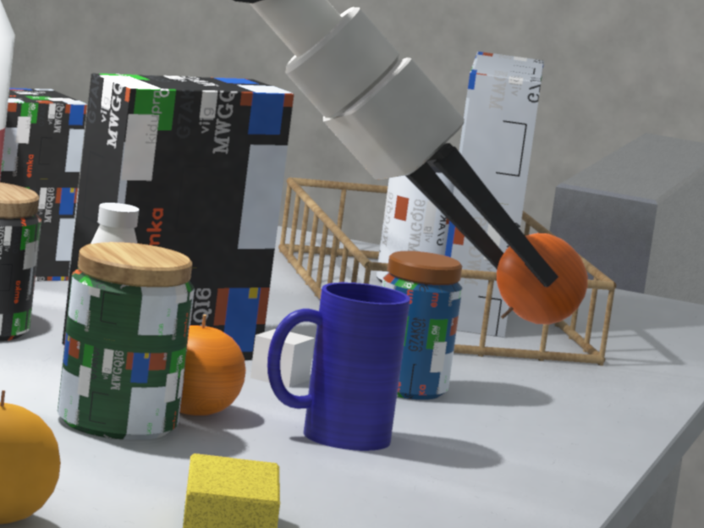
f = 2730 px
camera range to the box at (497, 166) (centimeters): 243
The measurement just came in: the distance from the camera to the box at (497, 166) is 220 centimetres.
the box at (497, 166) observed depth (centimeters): 220
